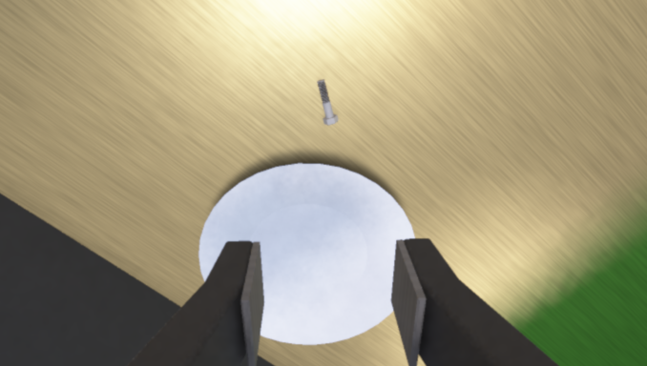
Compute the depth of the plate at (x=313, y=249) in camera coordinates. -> 0.351 m
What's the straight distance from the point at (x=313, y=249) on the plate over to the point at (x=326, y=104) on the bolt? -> 0.125 m
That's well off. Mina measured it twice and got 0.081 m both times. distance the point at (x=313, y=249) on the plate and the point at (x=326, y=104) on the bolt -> 0.081 m
